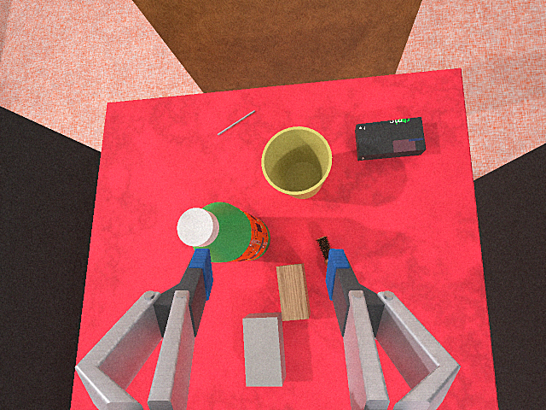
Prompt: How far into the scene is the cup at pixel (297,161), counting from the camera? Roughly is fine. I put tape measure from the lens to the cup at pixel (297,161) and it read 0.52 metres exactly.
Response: 0.52 metres.

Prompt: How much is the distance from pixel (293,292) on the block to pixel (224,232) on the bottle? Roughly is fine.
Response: 0.18 metres.

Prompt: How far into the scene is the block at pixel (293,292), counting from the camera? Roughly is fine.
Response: 0.45 metres.

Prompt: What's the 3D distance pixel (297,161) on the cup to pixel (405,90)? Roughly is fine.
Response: 0.23 metres.

